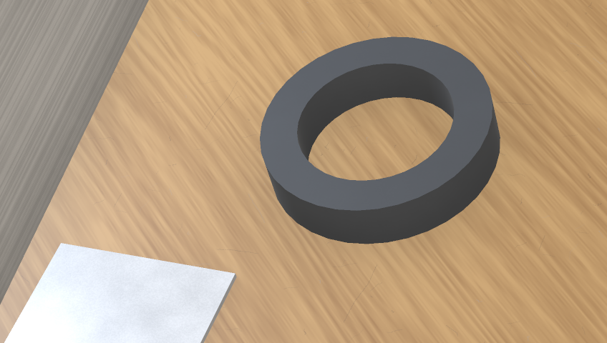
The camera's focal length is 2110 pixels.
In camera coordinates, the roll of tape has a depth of 96.6 centimeters.
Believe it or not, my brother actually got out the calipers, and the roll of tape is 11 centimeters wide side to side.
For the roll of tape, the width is 11 centimeters.
